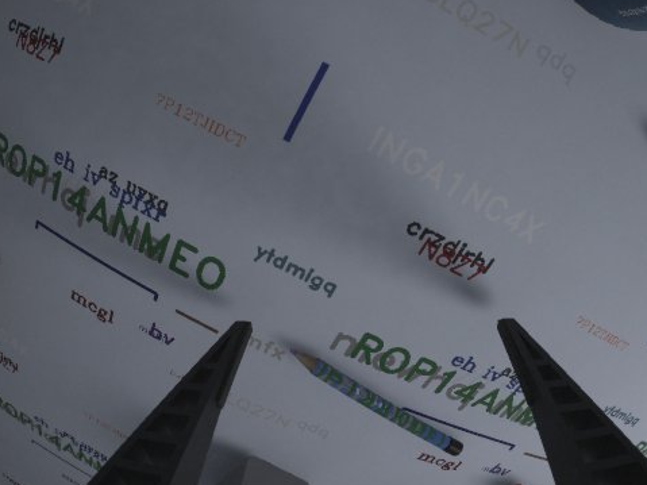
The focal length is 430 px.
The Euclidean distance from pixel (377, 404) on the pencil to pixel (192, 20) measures 7 inches.
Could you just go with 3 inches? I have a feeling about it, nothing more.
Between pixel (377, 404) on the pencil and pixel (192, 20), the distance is 7 inches.
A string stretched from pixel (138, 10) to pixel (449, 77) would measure 4 inches.
